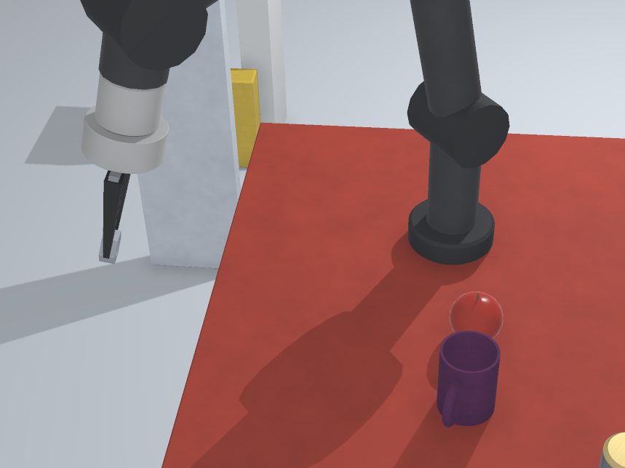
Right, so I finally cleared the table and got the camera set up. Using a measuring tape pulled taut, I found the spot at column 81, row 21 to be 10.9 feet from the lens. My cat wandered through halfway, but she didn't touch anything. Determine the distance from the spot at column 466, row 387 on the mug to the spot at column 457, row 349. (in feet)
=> Approx. 0.2 feet.
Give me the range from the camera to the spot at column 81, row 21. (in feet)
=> 10.9 feet.
